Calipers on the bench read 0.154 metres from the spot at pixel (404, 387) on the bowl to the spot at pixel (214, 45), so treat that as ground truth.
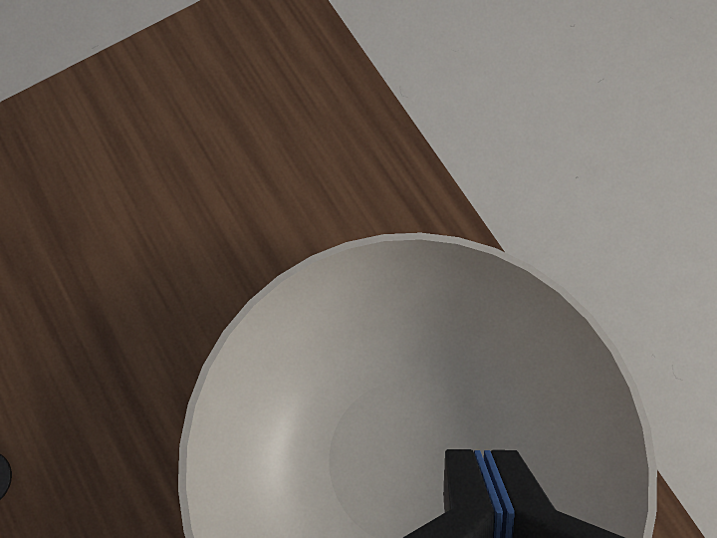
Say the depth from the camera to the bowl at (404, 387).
around 0.231 metres

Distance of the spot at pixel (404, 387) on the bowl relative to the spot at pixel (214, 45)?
0.154 metres

